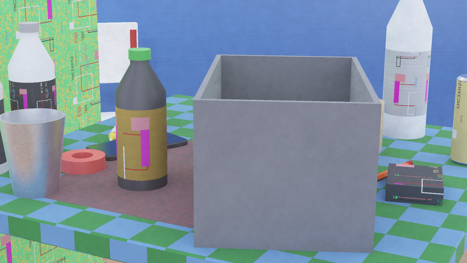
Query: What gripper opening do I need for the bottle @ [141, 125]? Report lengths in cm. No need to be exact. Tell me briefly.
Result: About 7 cm.
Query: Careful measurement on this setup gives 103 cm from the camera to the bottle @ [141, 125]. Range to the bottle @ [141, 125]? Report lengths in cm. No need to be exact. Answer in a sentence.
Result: It's 103 cm away.
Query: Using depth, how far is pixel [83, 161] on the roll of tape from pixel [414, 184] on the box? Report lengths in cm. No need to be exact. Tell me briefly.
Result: Straight line: 47 cm.
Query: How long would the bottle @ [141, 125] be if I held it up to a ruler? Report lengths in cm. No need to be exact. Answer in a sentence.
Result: It's 19 cm long.
